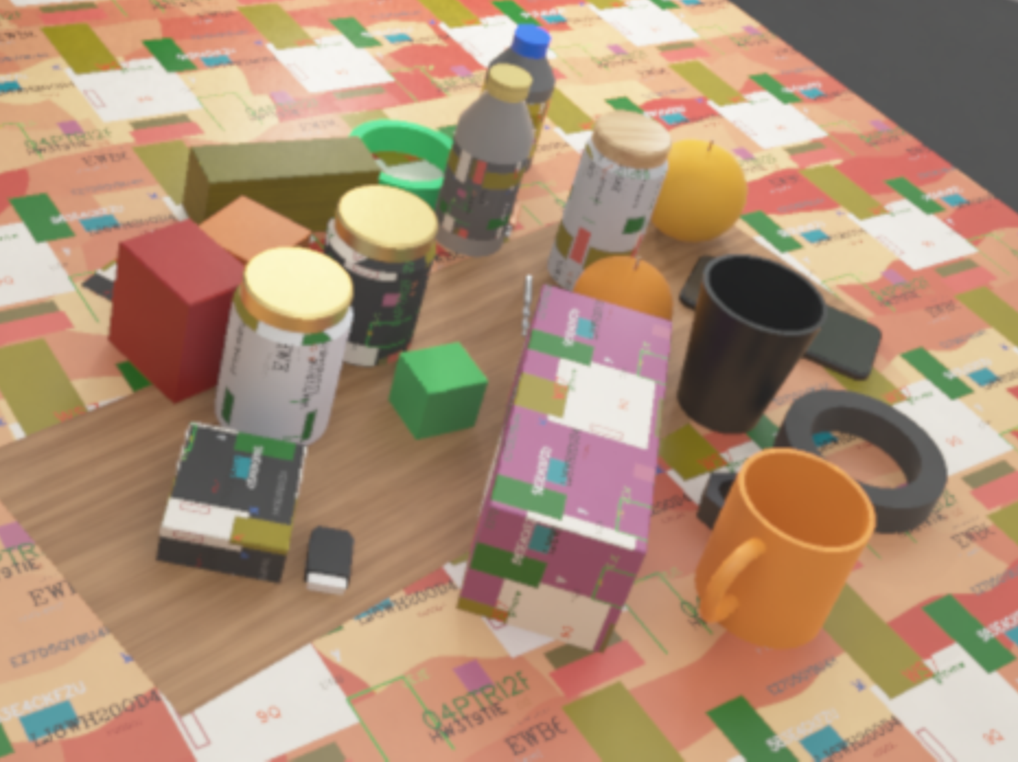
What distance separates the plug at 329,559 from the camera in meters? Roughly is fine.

~0.84 m.

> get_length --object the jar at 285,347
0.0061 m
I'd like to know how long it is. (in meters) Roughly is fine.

Roughly 0.11 m. The 0.0061 m figure must have the wrong number or unit.

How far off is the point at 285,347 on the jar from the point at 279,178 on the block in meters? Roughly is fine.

~0.23 m.

